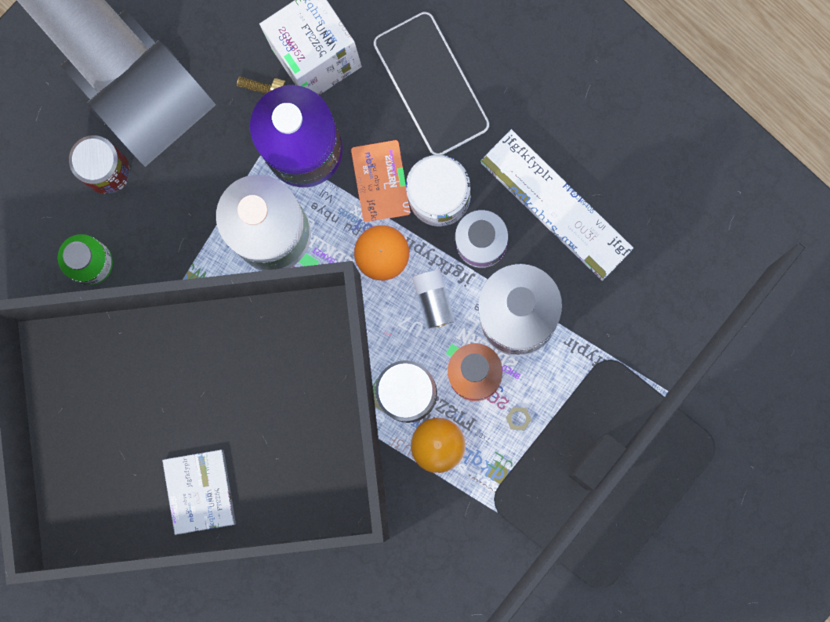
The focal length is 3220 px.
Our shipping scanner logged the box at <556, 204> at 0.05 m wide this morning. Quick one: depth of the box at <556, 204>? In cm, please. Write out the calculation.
Physical size ≈ 5.0 cm (from the question)
Opposite edges: (540, 221), (572, 189)
Size in the image = √((572 − 540)² + (221 − 189)²) = 45 px
Distance from the camera = focal length × physical size / size in the image = 3220 × 5.0 / 45 = 357.8 cm
